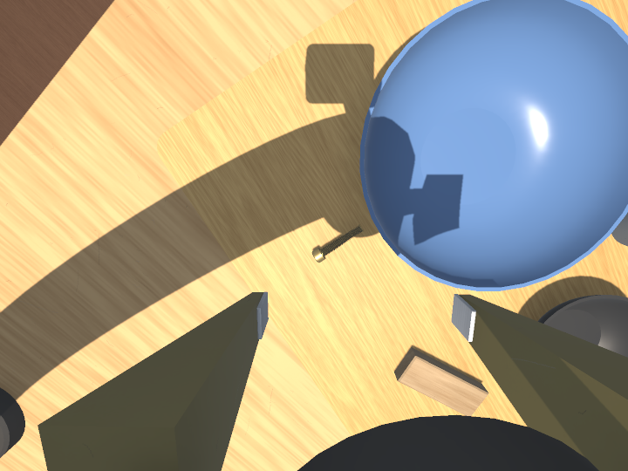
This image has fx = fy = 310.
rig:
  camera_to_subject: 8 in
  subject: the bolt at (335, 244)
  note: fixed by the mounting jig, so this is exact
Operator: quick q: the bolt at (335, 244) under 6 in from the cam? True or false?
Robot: false
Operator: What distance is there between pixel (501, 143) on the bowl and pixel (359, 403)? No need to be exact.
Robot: 8 in
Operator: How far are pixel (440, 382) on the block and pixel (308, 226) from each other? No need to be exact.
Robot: 6 in
